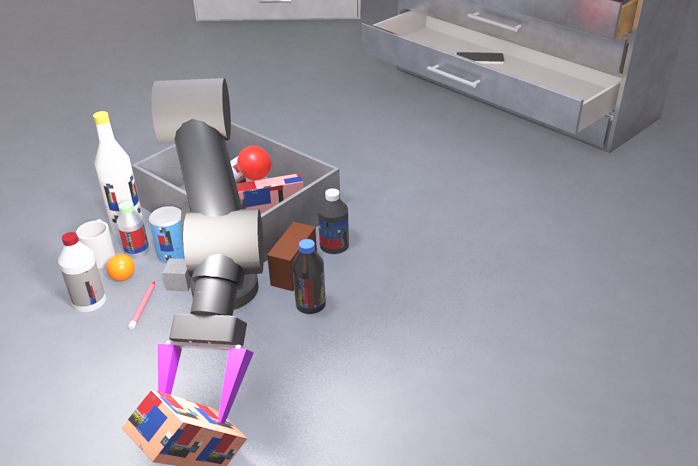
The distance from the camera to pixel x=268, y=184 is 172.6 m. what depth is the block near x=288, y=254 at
about 152.2cm
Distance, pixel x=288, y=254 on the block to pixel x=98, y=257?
about 43.6cm
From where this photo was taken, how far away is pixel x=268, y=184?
I think there's been a mix-up: it looks like 172.6cm, not 172.6 m.
